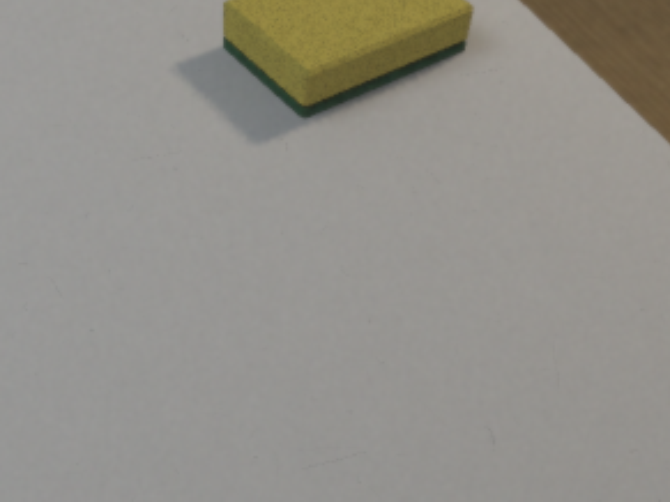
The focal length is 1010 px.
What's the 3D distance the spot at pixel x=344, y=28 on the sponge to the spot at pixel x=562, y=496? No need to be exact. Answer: 23 centimeters
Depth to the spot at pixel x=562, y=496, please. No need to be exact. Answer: 33 centimeters
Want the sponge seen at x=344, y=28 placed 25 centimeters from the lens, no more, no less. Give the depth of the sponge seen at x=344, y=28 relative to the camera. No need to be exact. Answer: 46 centimeters
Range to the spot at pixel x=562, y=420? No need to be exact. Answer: 35 centimeters
